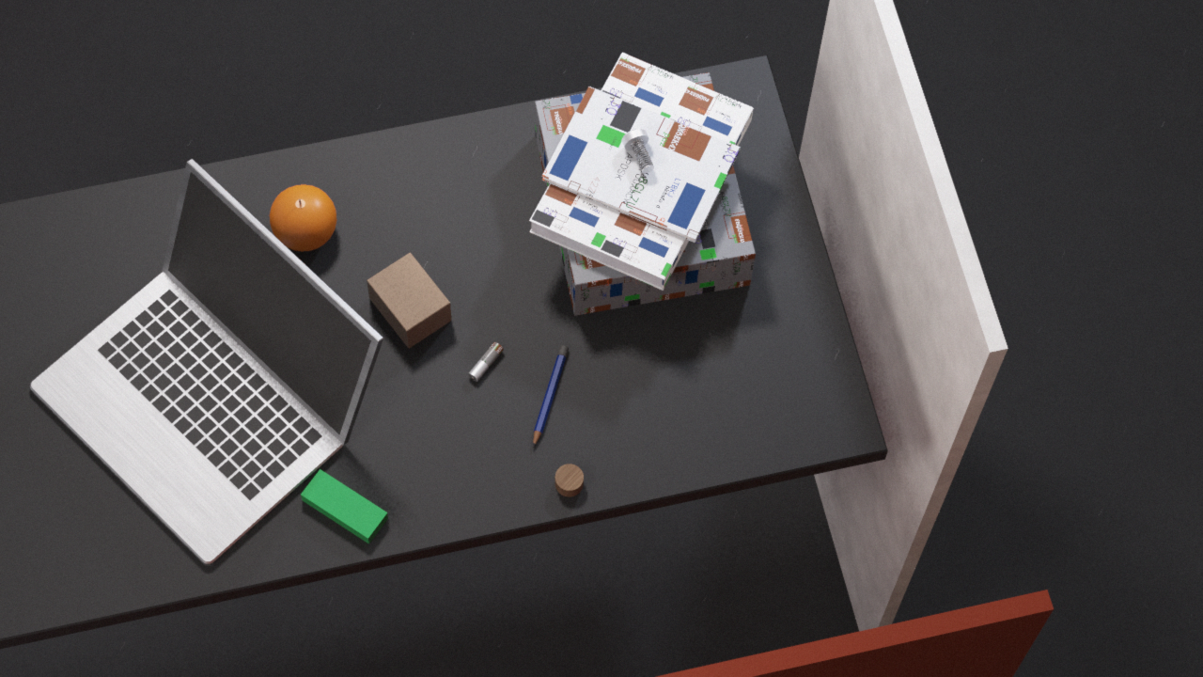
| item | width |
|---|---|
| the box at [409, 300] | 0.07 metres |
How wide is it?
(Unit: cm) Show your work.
Real span ≈ 7.0 cm (your figure)
Answer: 7.0 cm
